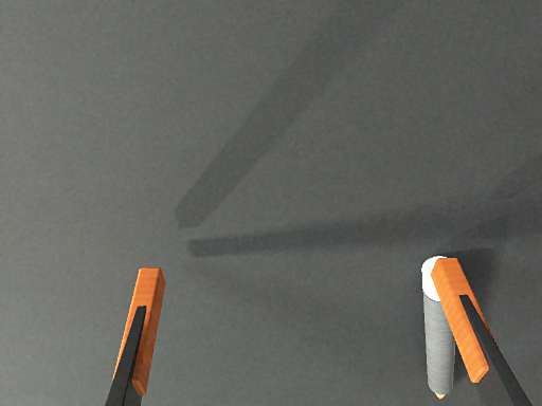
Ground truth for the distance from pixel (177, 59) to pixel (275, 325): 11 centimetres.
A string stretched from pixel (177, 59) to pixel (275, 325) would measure 11 centimetres.
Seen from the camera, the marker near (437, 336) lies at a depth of 15 centimetres.
